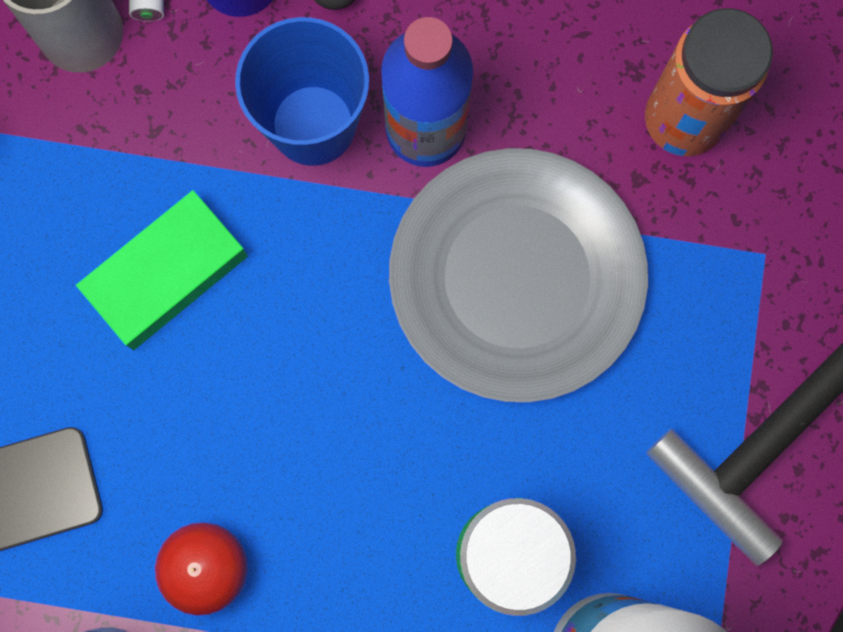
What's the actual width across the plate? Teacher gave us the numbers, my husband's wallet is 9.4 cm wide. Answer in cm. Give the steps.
Distance ≈ 95.4 cm
Endpoints: (389, 275), (647, 275)
Size in the image = 647 - 389 = 258 px
Focal length ≈ 1300 px
Real size = distance · size in the image / focal length = 95.4 · 258 / 1300 = 18.9 cm
